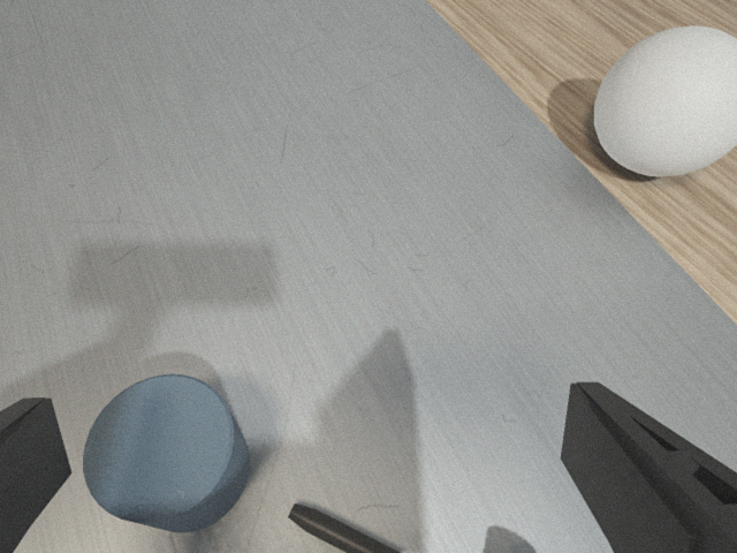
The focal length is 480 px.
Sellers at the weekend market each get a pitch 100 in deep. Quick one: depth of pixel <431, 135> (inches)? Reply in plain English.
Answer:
Roughly 9.9 in.
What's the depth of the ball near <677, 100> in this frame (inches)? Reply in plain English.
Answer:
That's 7.9 in.
